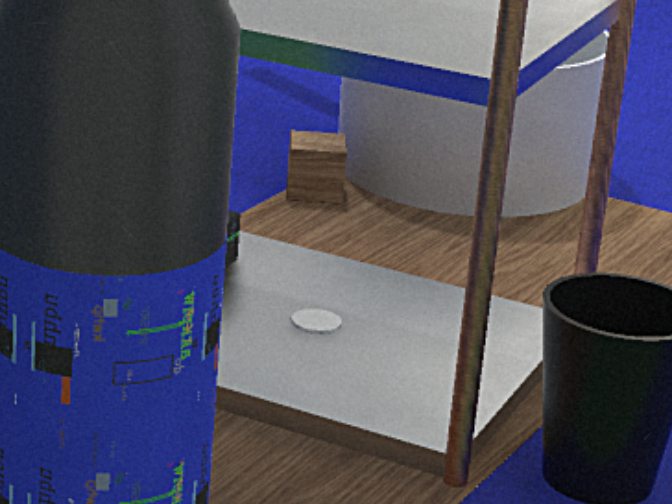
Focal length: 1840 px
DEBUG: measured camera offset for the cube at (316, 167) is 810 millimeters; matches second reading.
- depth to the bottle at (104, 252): 447 millimeters.
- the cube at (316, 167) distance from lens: 810 millimeters.
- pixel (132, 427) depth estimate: 468 millimeters.
